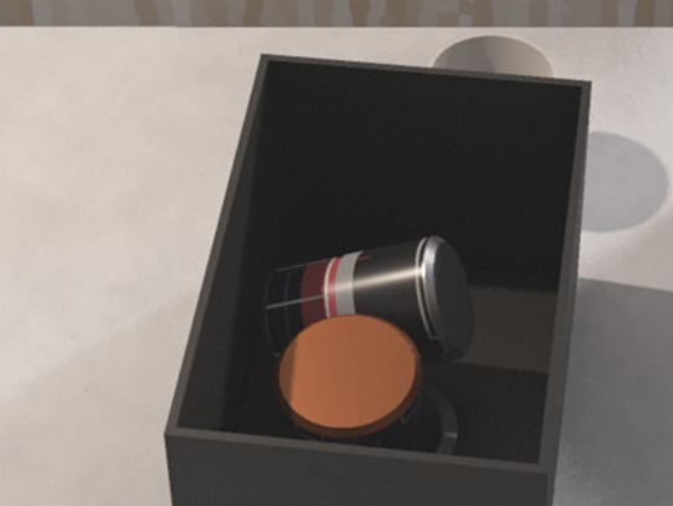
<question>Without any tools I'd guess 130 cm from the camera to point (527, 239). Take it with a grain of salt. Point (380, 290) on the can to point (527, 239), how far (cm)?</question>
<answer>~16 cm</answer>
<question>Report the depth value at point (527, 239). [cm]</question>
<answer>Depth: 153 cm.</answer>
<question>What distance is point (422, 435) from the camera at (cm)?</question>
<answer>147 cm from the camera.</answer>
